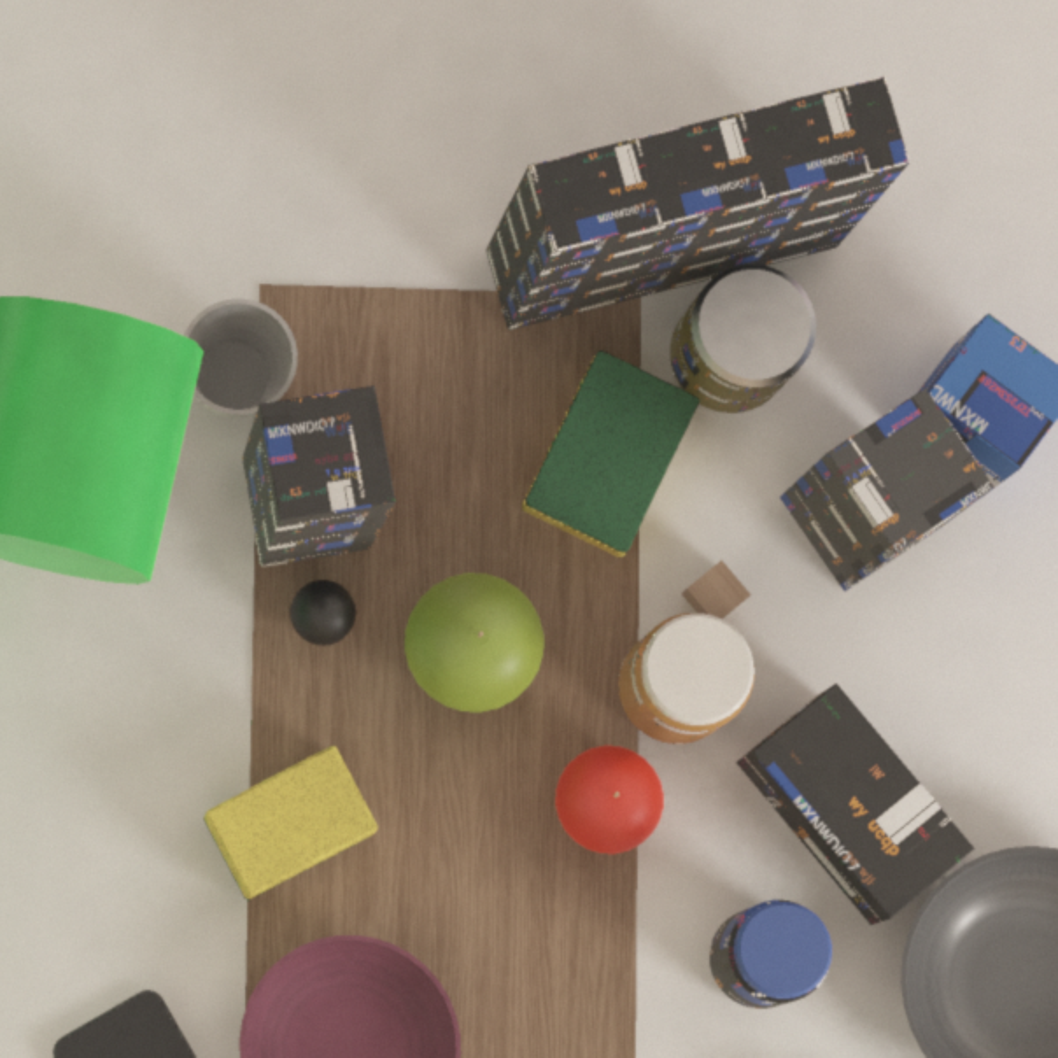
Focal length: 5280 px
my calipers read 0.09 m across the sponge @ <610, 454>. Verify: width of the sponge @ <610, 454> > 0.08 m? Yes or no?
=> yes
